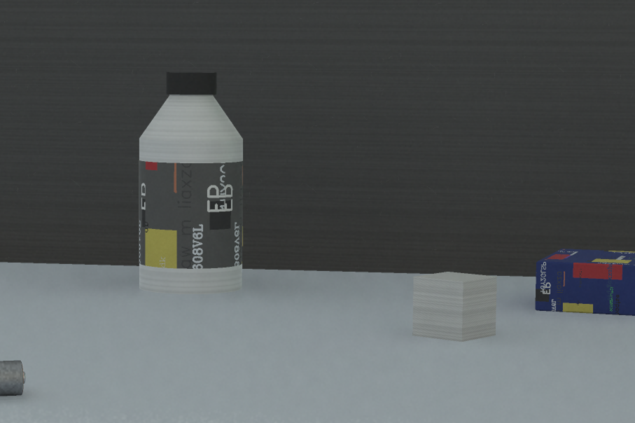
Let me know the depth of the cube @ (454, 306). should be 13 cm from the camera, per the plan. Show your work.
Physical size ≈ 4.2 cm
Edge pixels: (413, 305), (496, 307)
Size in the image = sqrt((496 - 413)^2 + (307 - 305)^2) = 83 px
Focal length ≈ 1850 px
Distance from the camera = focal length * physical size / size in the image = 1850 * 4.2 / 83 = 93.6 cm
